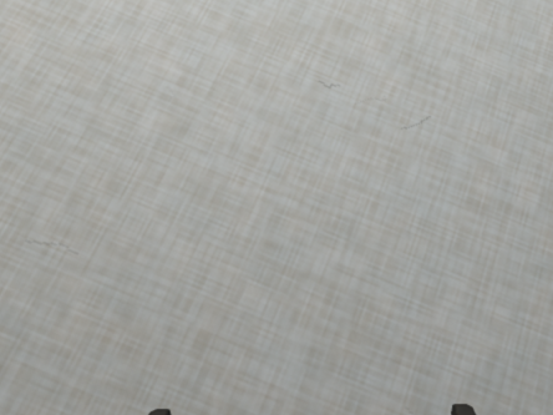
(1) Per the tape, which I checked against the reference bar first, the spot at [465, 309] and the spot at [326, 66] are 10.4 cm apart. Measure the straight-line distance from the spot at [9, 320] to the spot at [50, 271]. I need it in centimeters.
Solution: 1.9 cm
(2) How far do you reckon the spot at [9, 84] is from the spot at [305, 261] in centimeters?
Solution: 12.3 cm
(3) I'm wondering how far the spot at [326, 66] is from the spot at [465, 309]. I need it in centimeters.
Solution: 10.4 cm
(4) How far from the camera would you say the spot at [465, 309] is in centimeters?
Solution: 16.5 cm
